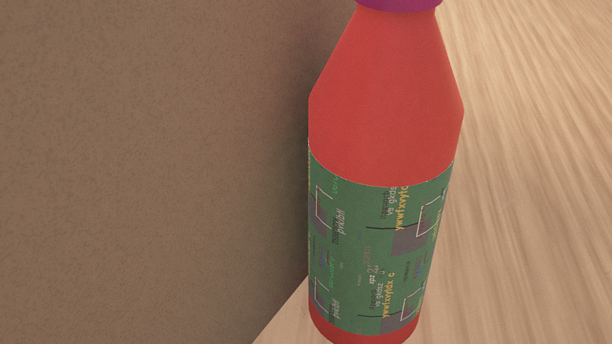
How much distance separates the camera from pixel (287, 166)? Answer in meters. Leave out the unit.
0.221
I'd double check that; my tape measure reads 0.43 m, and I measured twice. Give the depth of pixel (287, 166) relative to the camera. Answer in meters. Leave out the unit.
0.43
